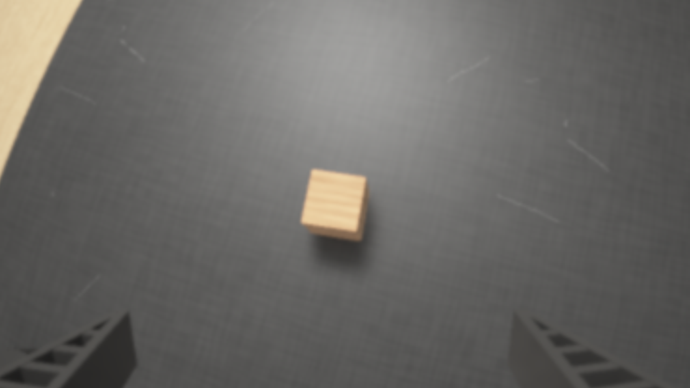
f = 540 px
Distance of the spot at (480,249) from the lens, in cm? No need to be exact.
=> 27
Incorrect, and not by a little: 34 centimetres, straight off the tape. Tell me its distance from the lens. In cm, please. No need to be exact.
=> 34
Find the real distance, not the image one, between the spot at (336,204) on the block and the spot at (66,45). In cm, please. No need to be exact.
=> 29
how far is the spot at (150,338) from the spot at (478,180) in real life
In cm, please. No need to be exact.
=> 25
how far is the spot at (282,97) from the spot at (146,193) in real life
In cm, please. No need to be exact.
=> 12
